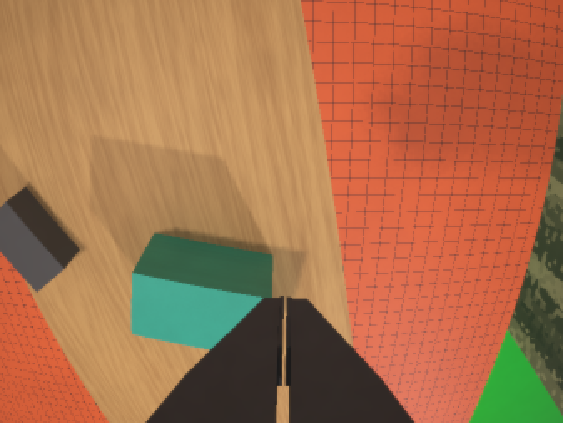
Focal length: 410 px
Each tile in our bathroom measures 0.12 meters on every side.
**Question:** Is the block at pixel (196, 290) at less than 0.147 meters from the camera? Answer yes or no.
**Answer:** no

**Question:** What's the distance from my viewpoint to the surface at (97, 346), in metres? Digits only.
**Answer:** 0.322

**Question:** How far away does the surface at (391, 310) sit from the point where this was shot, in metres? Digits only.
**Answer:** 0.308

